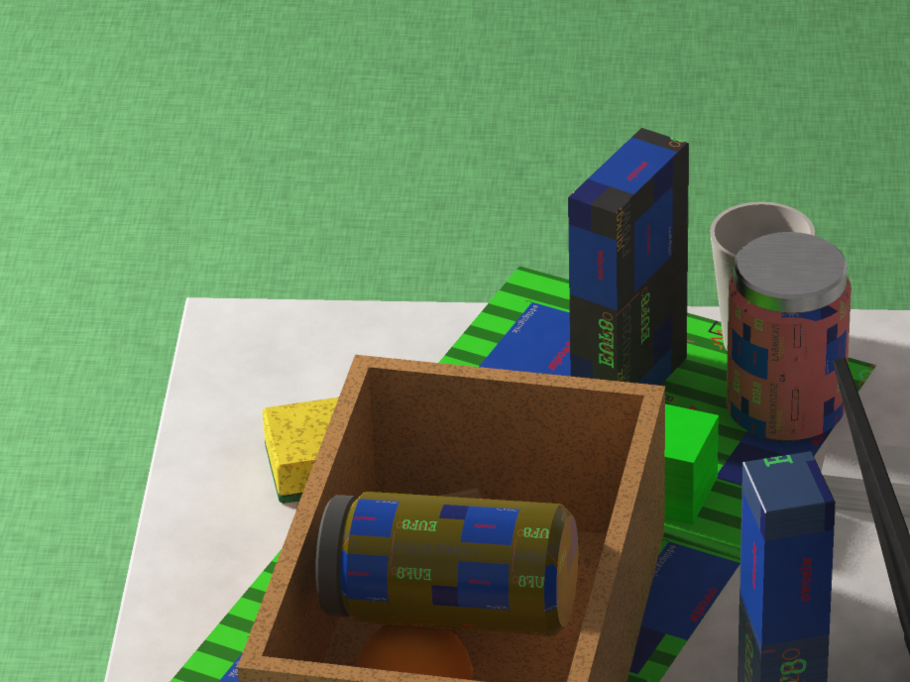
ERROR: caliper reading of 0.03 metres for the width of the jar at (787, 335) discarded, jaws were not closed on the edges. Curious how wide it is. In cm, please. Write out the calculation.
Depth ≈ 237.3 cm
Opposite edges: (728, 334), (848, 338)
Span in the image = sqrt((848 - 728)^2 + (338 - 334)^2) = 120 px
Focal length ≈ 3600 px
Real span = depth * span in the image / focal length = 237.3 * 120 / 3600 = 7.9 cm
